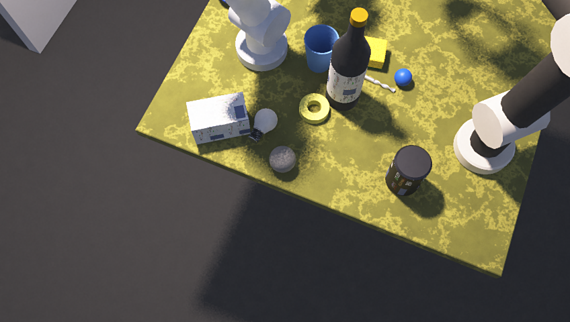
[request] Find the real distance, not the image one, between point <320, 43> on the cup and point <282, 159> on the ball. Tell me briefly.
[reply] Just about 304 mm.
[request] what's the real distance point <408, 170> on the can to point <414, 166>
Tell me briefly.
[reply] About 15 mm apart.
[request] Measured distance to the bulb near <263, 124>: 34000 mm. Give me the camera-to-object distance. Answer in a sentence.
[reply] About 1144 mm, going by the photo. Is 34000 mm a typo?
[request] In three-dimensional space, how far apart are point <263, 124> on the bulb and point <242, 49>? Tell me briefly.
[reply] Around 198 mm, point to point.
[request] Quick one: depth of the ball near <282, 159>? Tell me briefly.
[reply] Its depth is about 1102 mm.
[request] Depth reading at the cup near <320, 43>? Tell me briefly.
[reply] The depth is 1224 mm.
